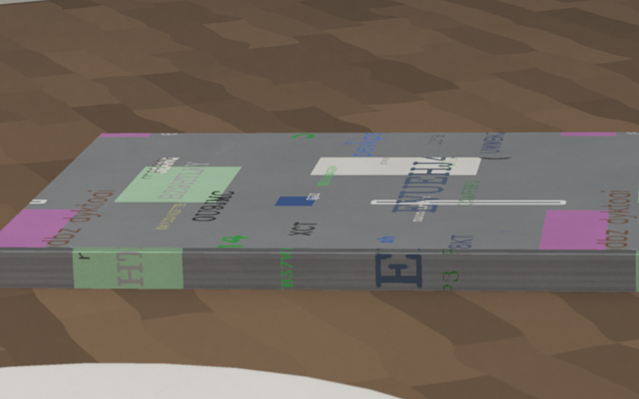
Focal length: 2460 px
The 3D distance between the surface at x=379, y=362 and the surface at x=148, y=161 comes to 6.7 inches.
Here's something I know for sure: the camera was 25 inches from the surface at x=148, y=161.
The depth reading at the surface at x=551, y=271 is 21.2 inches.
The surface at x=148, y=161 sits 25 inches from the camera.
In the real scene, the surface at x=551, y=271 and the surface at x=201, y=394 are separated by 5 inches, point to point.
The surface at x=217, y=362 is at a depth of 19.5 inches.
